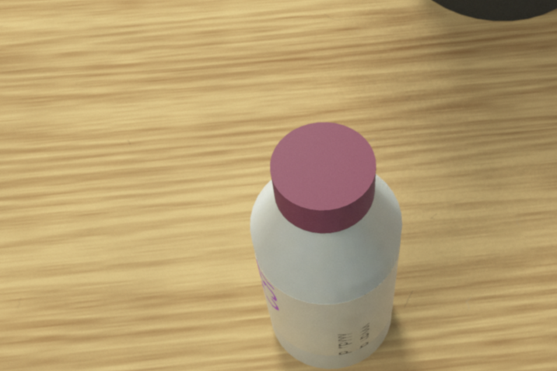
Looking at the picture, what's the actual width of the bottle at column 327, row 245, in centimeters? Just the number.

4.6

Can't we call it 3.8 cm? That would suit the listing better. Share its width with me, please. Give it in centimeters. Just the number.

4.6

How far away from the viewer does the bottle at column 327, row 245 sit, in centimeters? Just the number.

22

